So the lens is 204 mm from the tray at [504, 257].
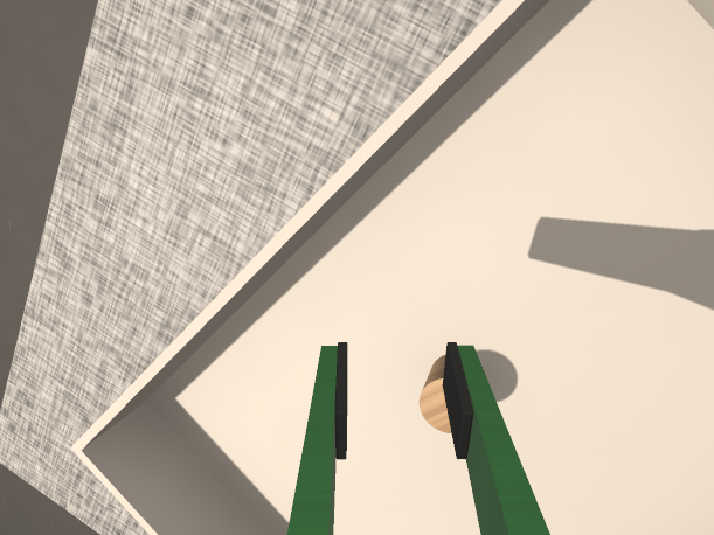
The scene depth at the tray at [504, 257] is 204 mm.
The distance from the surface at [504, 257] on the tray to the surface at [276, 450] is 141 mm.
